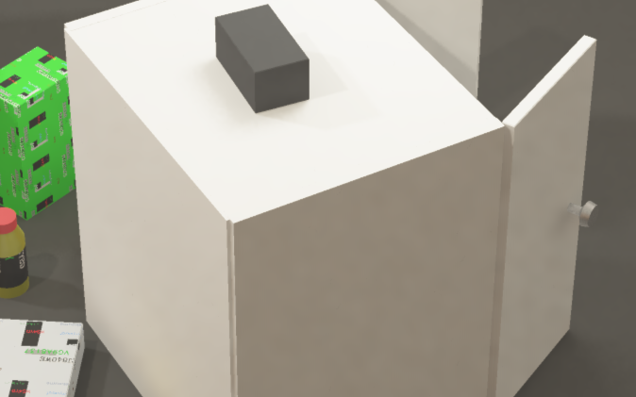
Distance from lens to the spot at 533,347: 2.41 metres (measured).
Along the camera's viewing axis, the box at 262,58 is 2.15 metres out.
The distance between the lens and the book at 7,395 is 2.37 metres.
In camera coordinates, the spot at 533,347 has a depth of 2.41 metres.
